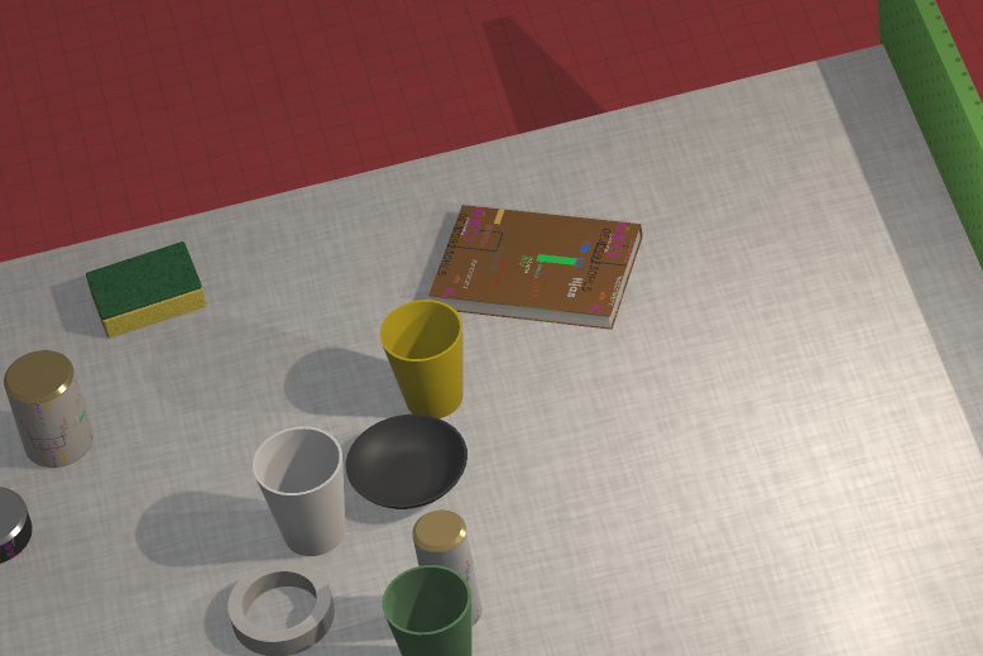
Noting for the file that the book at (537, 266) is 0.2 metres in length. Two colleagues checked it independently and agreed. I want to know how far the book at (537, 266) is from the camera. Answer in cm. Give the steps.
Real span = 20.0 cm (from the question)
Endpoints: (443, 255), (628, 277)
Apparent span = √((628 - 443)² + (277 - 255)²) = 186 px
Focal length ≈ 3940 px
Distance from the camera = focal length × real span / apparent span = 3940 × 20.0 / 186 = 423.7 cm
